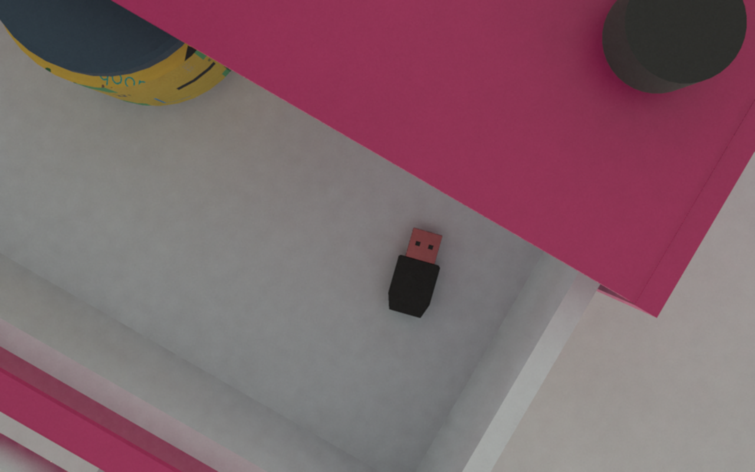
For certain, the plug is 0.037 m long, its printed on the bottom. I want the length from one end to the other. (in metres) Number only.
0.037
